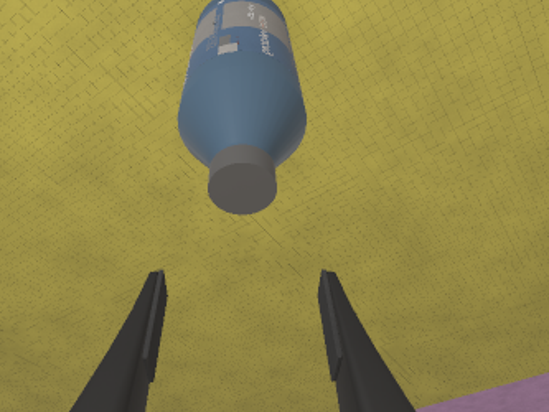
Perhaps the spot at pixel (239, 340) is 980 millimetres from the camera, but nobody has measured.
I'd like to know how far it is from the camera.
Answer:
roughly 596 millimetres
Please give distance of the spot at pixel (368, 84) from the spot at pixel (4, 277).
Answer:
roughly 438 millimetres
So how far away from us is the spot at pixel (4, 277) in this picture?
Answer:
roughly 484 millimetres
